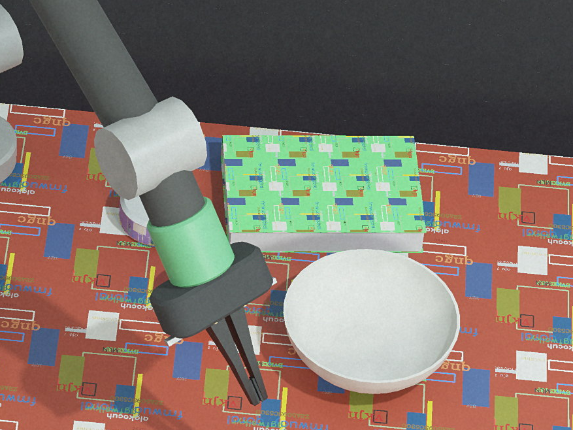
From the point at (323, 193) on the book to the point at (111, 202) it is 23 cm.
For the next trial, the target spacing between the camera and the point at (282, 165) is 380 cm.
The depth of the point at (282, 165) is 350 cm.
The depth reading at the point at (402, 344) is 337 cm.
